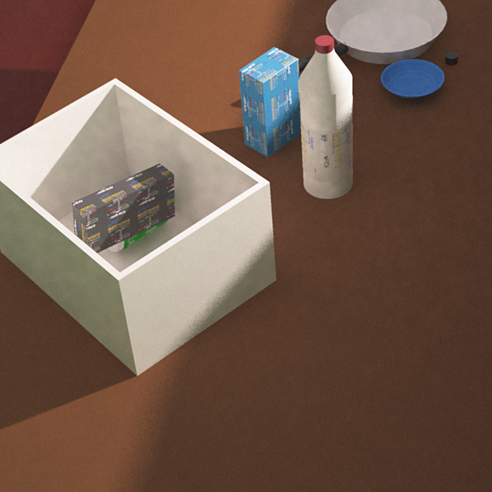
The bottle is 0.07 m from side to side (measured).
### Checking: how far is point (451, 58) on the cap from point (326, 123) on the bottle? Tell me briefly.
I get 0.39 m.

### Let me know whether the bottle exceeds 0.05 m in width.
Yes.

